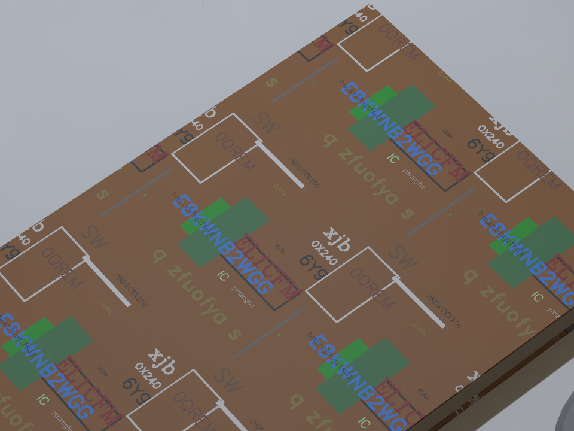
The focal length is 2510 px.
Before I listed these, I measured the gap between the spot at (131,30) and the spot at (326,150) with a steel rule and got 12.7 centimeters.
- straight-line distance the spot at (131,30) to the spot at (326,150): 12.7 centimeters.
